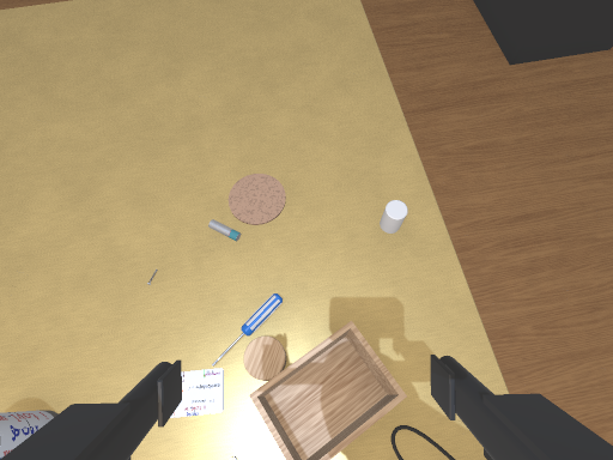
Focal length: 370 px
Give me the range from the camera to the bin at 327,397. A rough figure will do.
around 0.47 m
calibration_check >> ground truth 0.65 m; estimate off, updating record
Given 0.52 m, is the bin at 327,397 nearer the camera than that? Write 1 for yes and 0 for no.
0
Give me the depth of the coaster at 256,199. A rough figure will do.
around 0.81 m
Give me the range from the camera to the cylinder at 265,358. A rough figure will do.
around 0.65 m
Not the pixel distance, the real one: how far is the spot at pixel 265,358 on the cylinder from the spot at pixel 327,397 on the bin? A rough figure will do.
around 0.13 m
